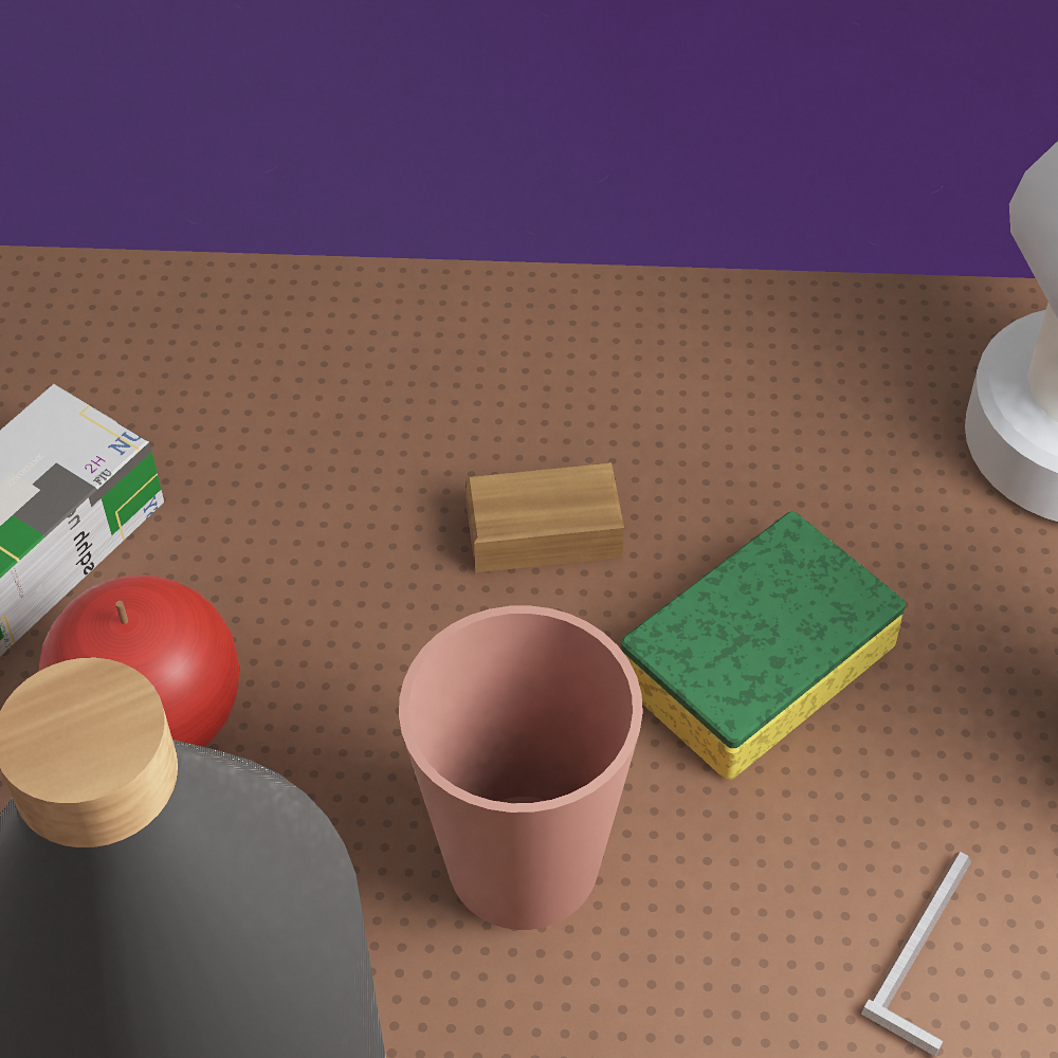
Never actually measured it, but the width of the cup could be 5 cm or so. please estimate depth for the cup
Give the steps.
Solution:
True size: about 6.9 cm
Edges: (402, 731), (620, 795)
Apparent size = sqrt((620 - 402)^2 + (795 - 731)^2) = 227 px
Focal length: about 1990 px
Distance = focal length * true size / apparent size = 1990 * 6.9 / 227 = 60.5 cm
